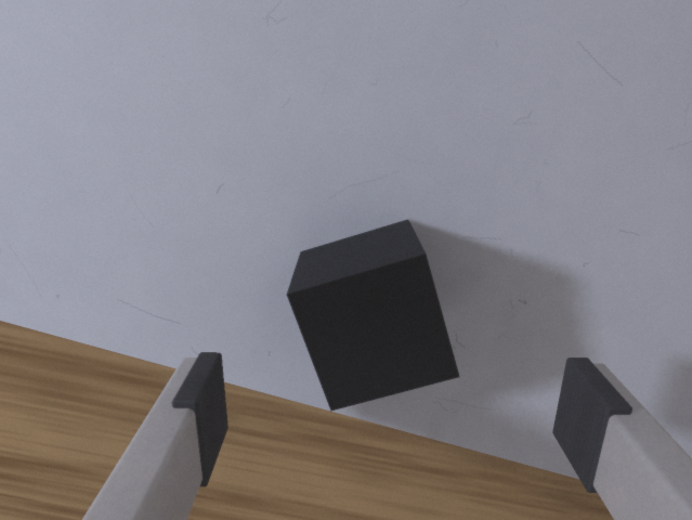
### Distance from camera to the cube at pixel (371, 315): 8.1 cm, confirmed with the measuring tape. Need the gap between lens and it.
8.1 cm

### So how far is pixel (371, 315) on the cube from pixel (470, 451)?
about 6.4 cm

